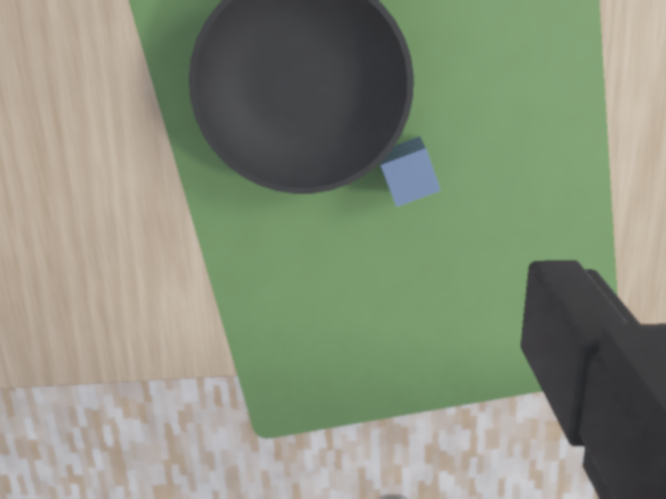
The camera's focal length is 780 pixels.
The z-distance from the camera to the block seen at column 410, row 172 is 0.376 m.
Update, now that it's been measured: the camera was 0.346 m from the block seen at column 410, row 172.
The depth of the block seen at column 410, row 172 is 0.346 m.
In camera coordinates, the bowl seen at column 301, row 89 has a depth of 0.348 m.
